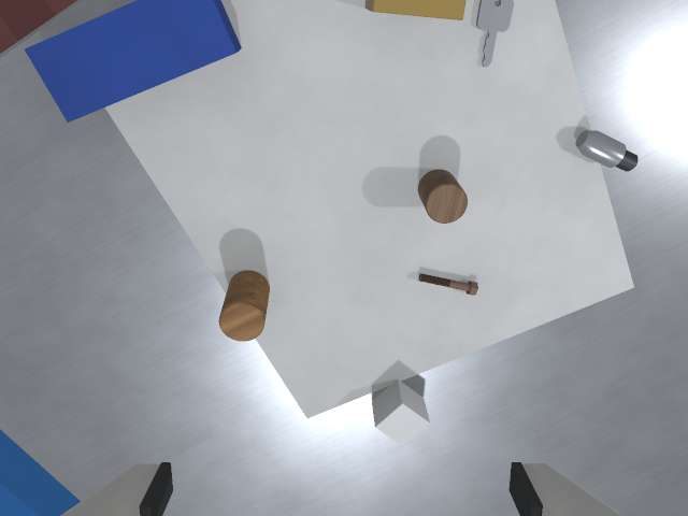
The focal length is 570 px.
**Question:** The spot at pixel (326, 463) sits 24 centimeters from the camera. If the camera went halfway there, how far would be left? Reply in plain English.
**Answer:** Going by the figure you gave, it's 12 centimeters.

